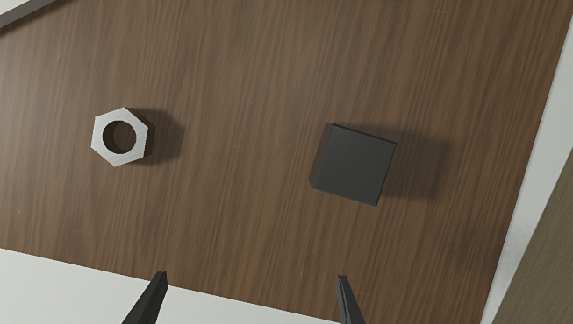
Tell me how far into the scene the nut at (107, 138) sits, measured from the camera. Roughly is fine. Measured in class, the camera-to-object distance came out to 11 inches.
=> 11 inches
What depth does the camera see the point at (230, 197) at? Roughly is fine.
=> 12 inches
